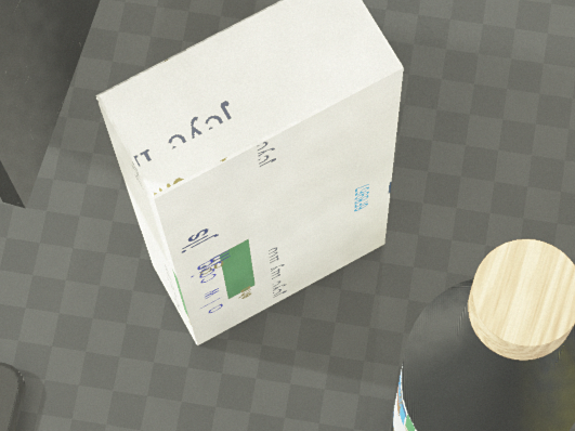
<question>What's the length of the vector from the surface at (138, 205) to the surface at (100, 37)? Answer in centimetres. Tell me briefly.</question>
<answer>Roughly 15.7 centimeters in a straight line.</answer>
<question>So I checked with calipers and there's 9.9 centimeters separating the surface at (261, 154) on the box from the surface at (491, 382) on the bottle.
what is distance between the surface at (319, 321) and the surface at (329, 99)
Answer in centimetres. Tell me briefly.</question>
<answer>Straight line: 19.5 centimeters.</answer>
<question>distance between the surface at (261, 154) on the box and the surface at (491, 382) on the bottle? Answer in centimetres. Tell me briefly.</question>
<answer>Using the given value, 9.9 centimeters.</answer>
